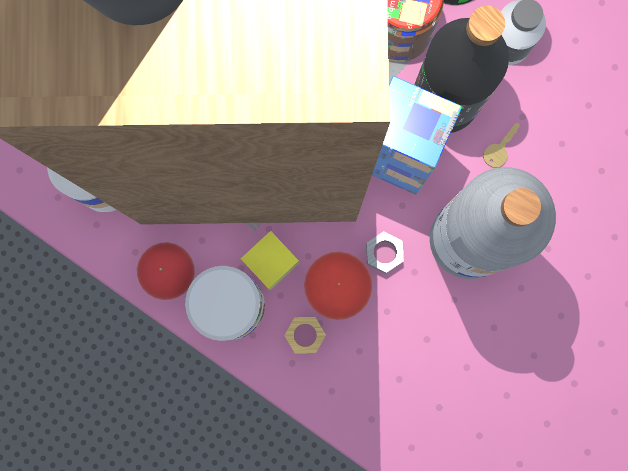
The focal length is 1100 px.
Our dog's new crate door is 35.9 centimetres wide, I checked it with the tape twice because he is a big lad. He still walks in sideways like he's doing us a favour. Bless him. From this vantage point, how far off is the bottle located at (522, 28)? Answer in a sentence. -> I'd say 111.3 centimetres.
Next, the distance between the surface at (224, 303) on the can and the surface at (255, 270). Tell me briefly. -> roughly 8 centimetres
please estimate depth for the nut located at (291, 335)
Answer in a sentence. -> The depth is 117.5 centimetres.
